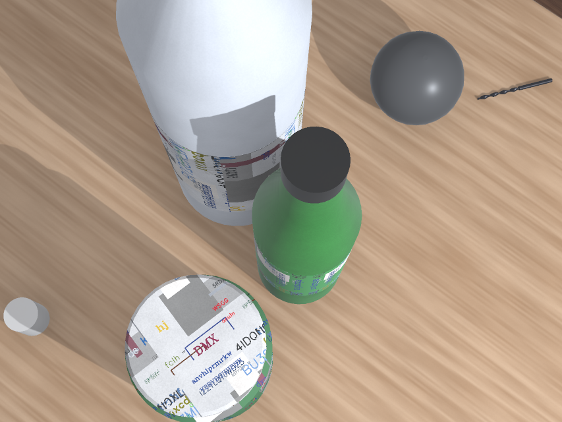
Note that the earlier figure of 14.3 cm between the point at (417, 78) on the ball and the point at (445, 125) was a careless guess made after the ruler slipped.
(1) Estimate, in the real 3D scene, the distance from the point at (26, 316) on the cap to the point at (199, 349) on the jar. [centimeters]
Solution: About 16 cm
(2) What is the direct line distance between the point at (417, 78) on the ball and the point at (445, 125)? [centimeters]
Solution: About 7.2 cm
